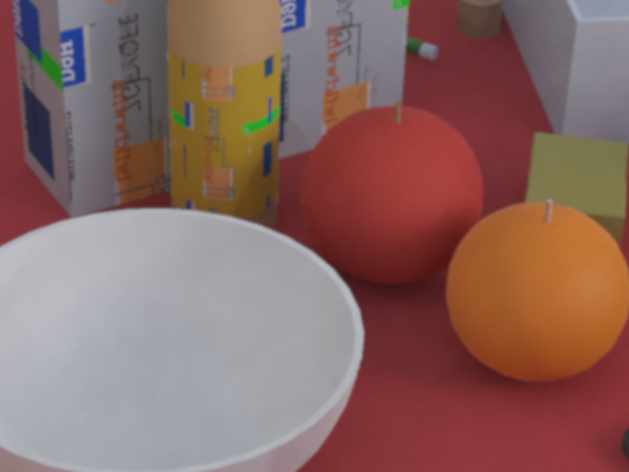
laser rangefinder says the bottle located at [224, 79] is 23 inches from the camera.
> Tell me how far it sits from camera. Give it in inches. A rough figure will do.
23
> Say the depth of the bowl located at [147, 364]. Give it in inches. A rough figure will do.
22
